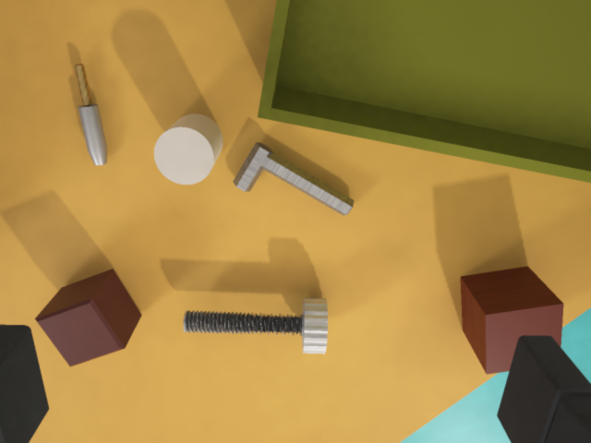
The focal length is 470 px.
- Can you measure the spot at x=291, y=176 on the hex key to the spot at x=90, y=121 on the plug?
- 4 inches
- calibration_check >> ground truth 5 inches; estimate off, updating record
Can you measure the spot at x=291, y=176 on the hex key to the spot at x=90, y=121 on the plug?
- 5 inches
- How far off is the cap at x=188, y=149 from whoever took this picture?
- 10 inches
